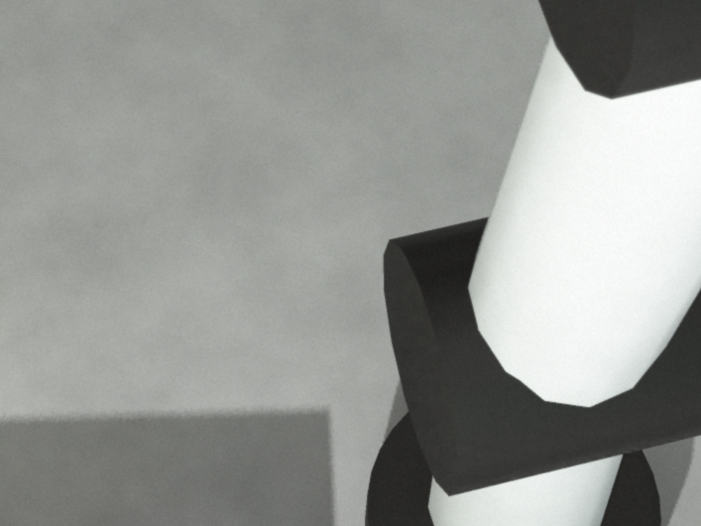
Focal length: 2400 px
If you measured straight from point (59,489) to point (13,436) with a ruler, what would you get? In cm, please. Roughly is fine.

3 cm

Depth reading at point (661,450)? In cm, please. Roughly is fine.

101 cm

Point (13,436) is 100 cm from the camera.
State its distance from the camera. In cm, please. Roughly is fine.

100 cm

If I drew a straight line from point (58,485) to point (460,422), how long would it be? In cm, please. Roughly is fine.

27 cm

